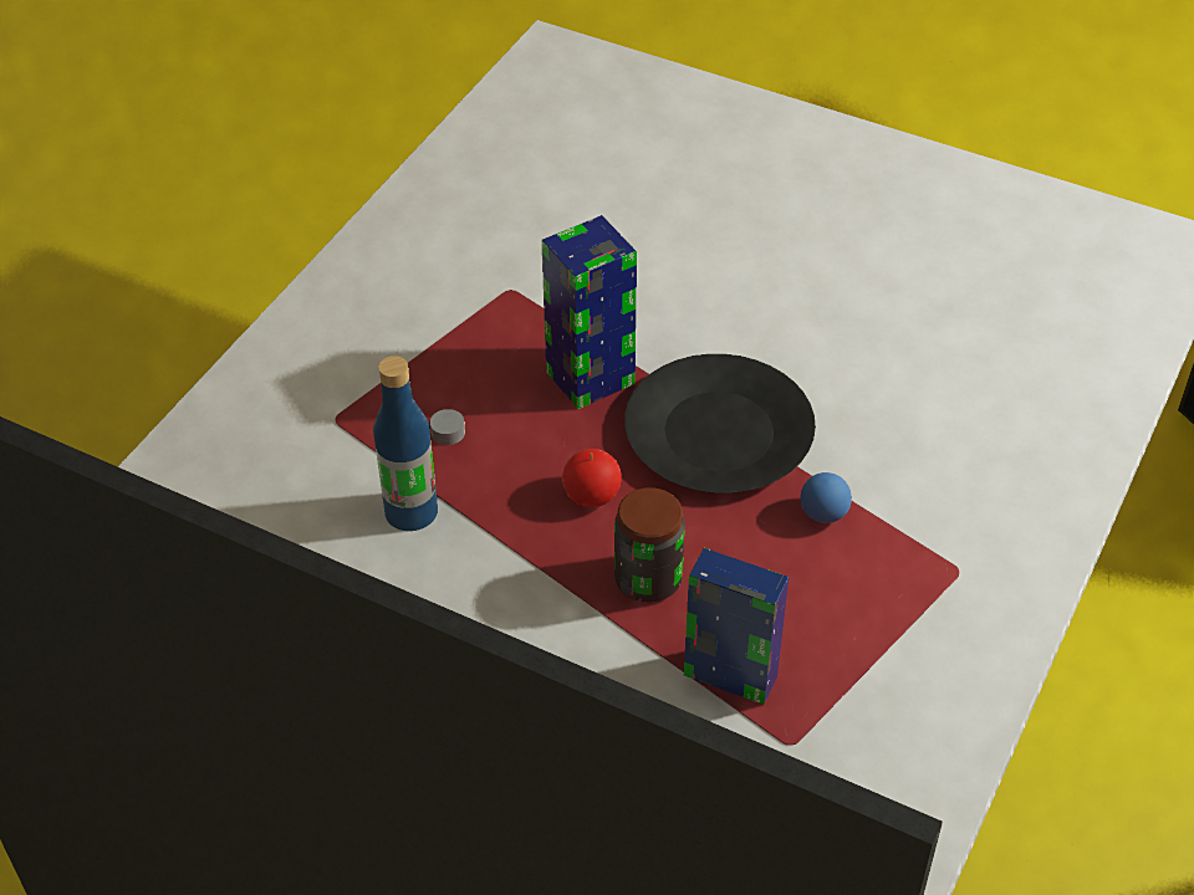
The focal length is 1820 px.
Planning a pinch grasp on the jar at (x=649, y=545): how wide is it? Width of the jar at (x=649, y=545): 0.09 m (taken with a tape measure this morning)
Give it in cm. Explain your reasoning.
Actual span = 9.0 cm (your figure)
No estimate is needed, so the answer is 9.0 cm.
